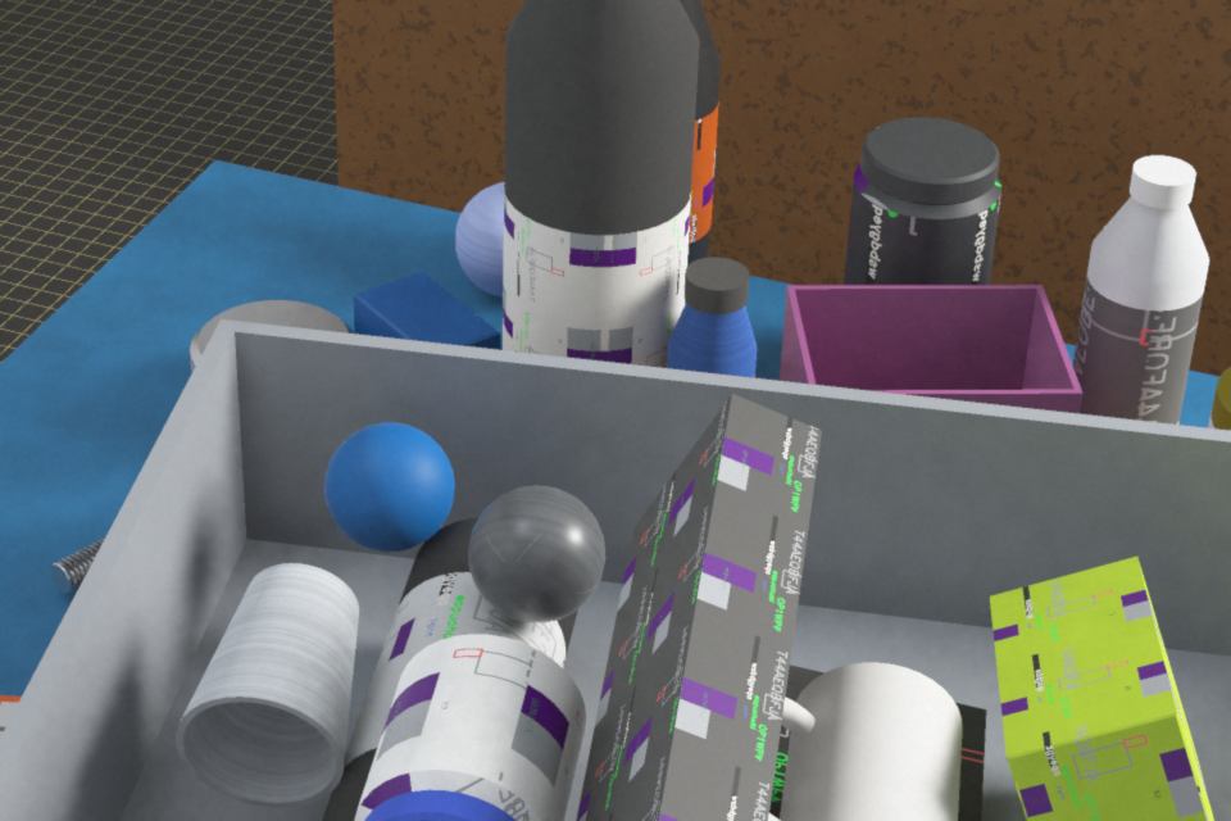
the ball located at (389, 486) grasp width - 5.6 cm
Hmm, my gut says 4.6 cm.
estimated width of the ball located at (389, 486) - 5.6 cm
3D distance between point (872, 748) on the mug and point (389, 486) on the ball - 26.1 cm
